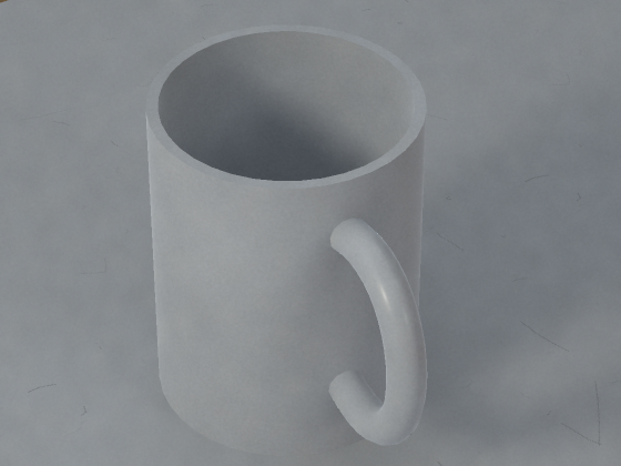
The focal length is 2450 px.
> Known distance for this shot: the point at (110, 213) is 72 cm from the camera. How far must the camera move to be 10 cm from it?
62 cm.
